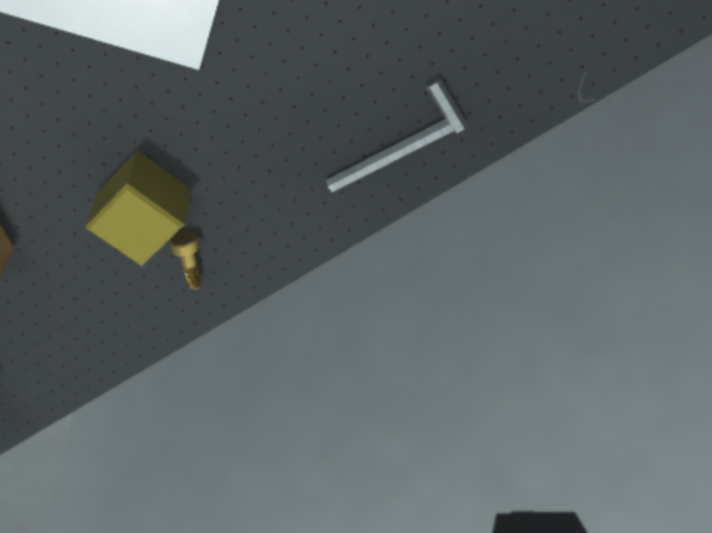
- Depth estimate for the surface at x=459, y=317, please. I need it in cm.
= 79.4
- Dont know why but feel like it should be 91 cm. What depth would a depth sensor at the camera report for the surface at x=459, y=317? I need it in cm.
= 79.4
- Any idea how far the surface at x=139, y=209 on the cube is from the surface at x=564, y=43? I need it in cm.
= 16.1
